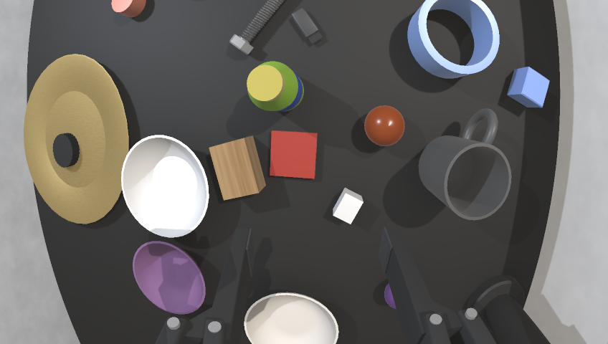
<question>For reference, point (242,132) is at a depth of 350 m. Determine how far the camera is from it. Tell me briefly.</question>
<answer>350 m can't be right. It looks like about 350 mm.</answer>
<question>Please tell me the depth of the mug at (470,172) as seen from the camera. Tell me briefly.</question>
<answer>The depth is 328 mm.</answer>
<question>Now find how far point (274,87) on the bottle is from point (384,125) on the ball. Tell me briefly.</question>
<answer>~116 mm</answer>
